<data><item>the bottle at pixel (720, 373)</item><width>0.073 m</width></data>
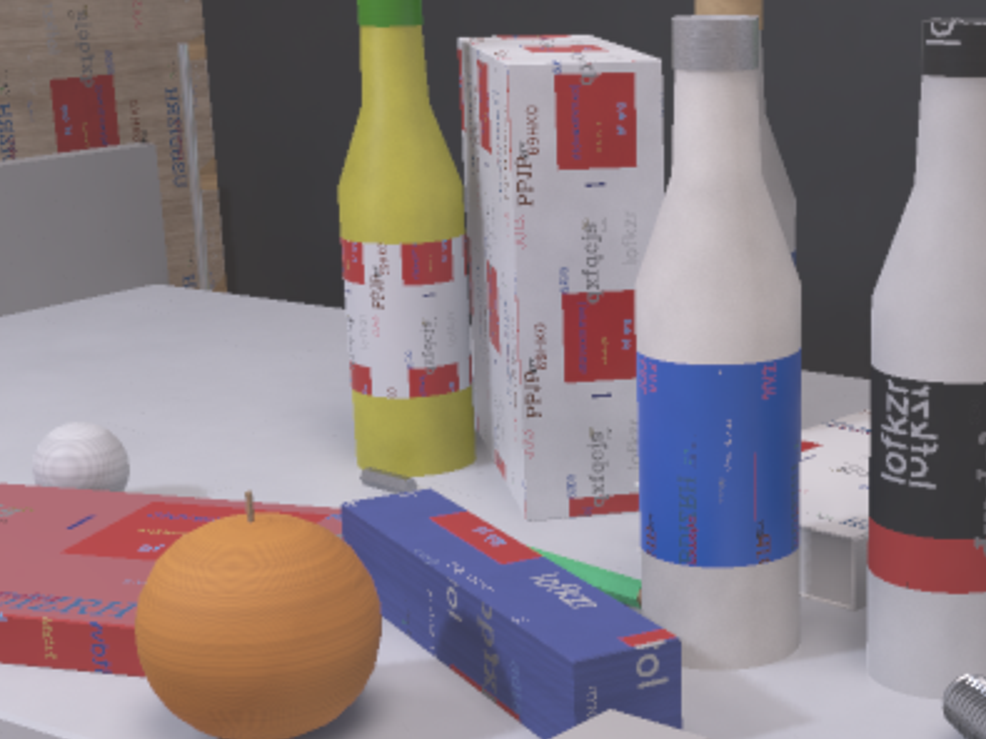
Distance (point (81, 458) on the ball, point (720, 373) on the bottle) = 0.449 m
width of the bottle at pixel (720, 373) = 0.073 m
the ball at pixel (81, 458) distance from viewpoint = 1.135 m
